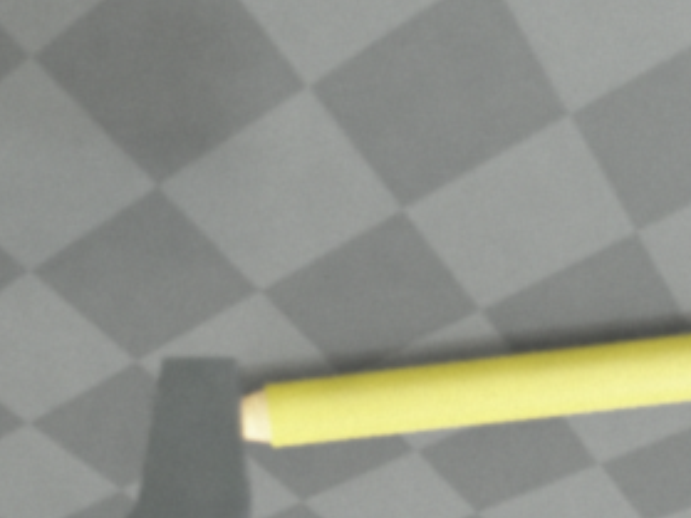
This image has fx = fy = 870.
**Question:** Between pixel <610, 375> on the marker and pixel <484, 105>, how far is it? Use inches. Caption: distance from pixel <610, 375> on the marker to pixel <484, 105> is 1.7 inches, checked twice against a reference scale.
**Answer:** 1.7

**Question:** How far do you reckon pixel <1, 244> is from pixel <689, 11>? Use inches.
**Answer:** 3.2

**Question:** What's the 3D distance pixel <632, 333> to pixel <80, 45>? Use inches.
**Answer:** 3.3

